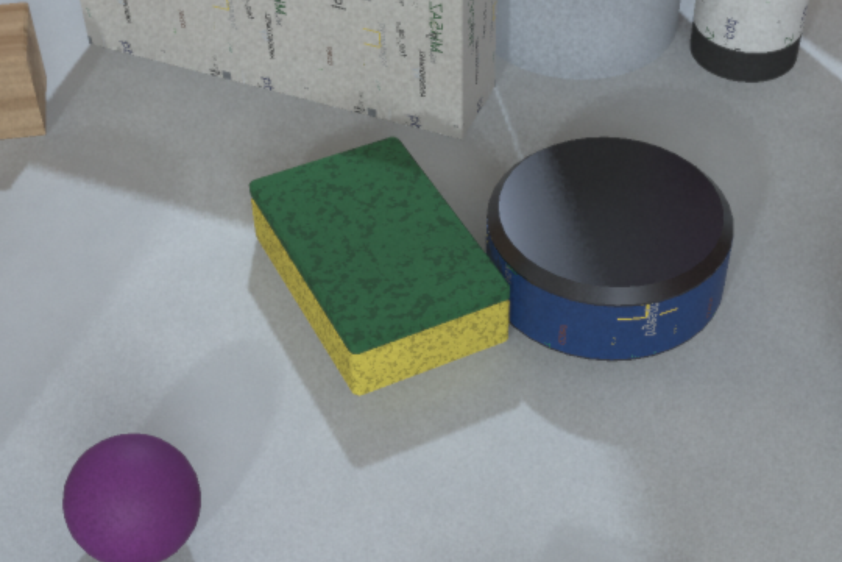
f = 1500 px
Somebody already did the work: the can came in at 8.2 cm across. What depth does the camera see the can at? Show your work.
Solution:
Actual size = 8.2 cm, as given
Edge pixels: (487, 248), (730, 248)
Size in the image = 730 - 487 = 243 px
Distance from the camera = focal length * actual size / size in the image = 1500 * 8.2 / 243 = 50.6 cm
